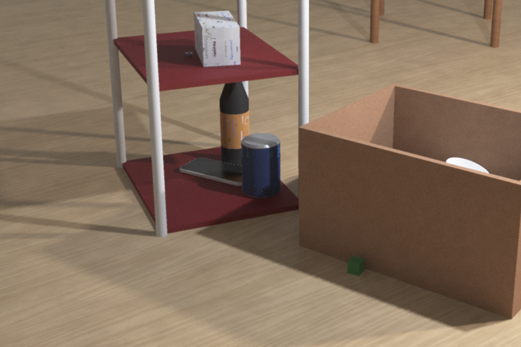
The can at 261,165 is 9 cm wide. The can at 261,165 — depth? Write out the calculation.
Real span = 9.0 cm (as stated)
Opposite edges: (241, 165), (280, 165)
Apparent span = 280 - 241 = 39 px
Focal length ≈ 900 px
Distance = focal length × real span / apparent span = 900 × 9.0 / 39 = 207.7 cm
